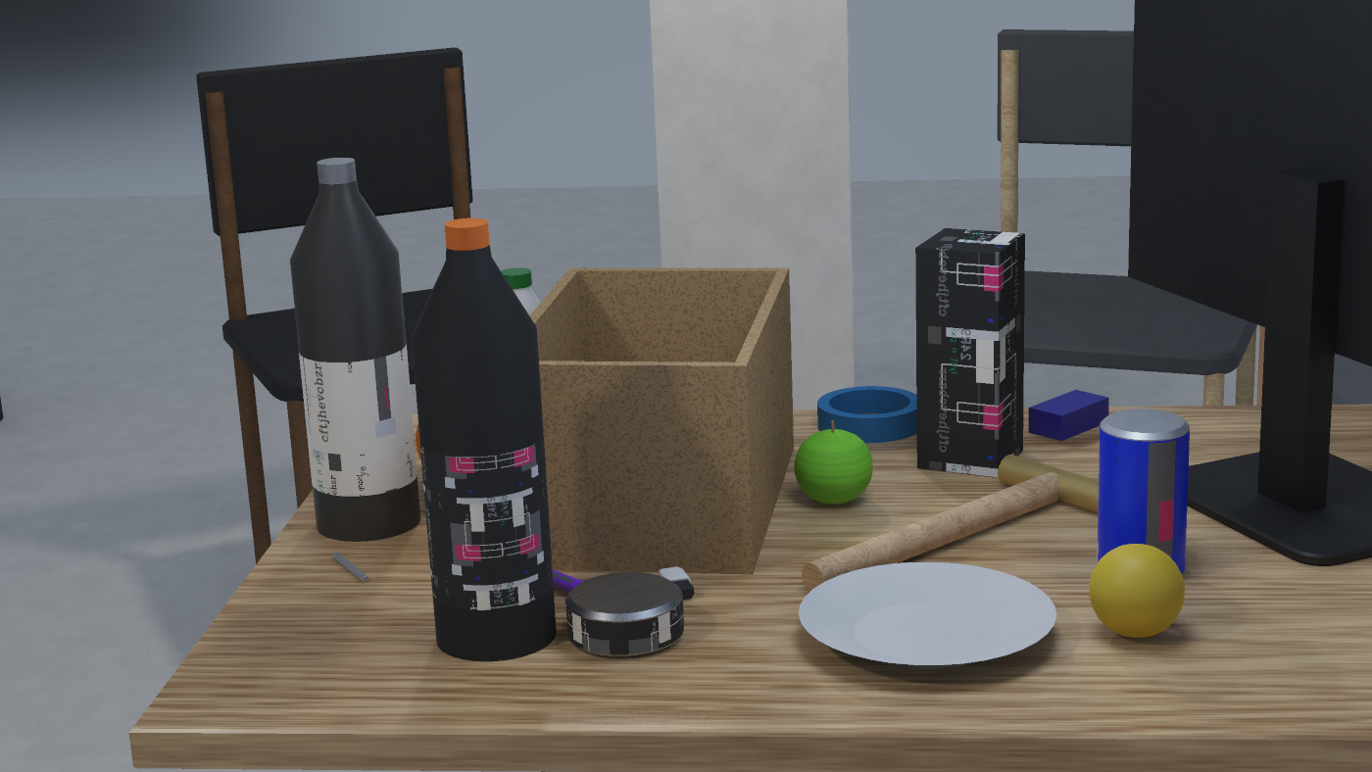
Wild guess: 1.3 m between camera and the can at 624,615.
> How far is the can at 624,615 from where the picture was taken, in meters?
1.47 m
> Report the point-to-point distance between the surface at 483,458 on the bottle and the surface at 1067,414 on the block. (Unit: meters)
0.66 m
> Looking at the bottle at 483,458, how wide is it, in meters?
0.09 m
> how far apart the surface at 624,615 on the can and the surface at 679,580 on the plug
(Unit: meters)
0.12 m
